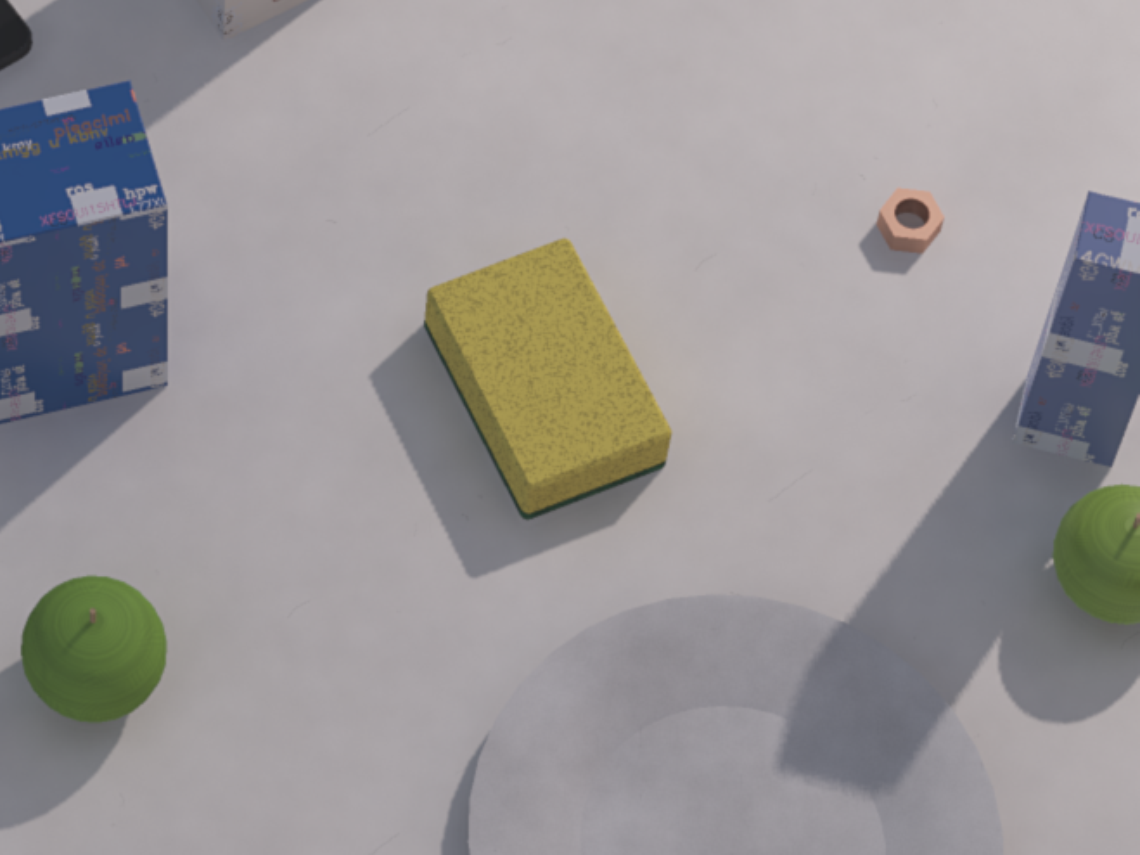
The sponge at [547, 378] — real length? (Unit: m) 0.12 meters.
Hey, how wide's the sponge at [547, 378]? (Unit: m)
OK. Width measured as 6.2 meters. It looks closer to 0.08 meters, so I'd double-check that 6.2 meters.
